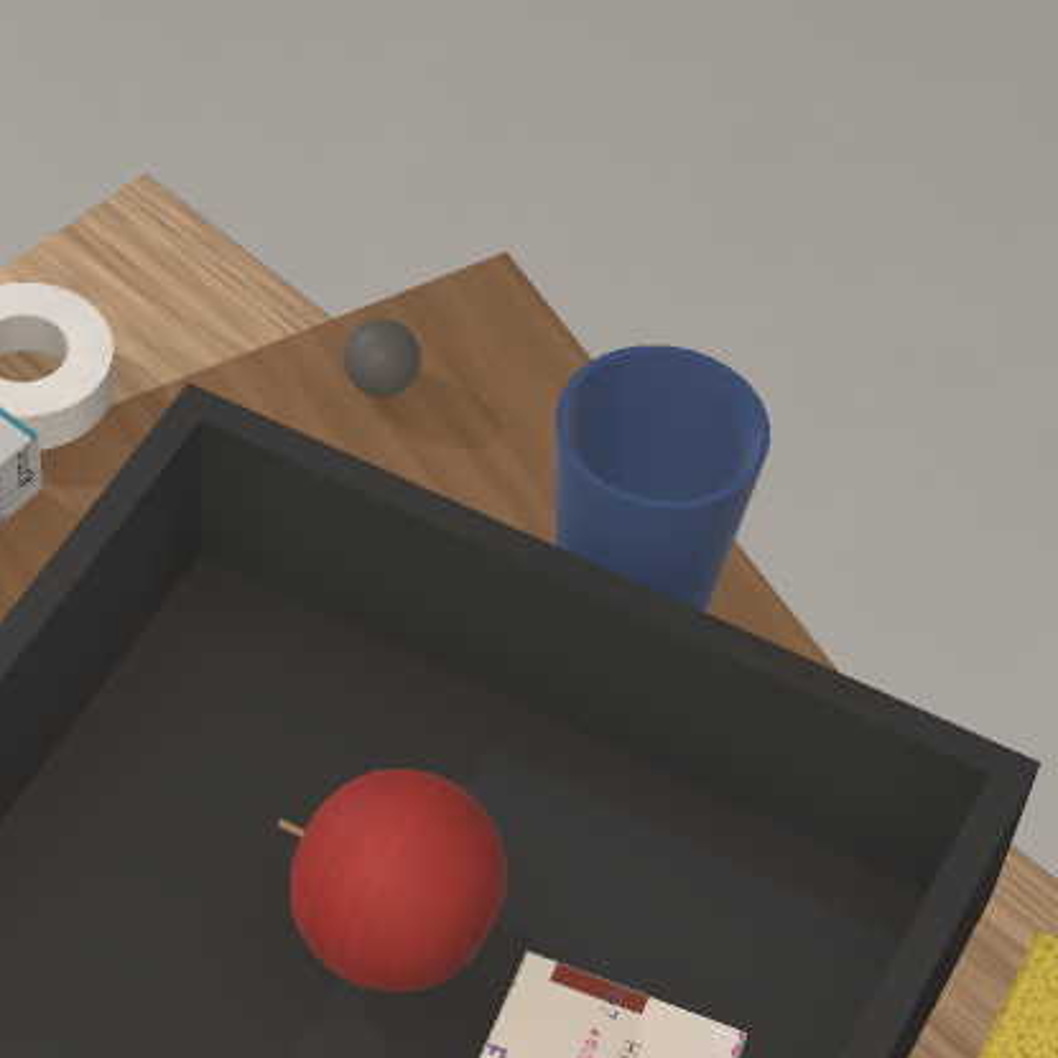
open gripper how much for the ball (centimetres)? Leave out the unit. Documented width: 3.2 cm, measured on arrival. 3.2
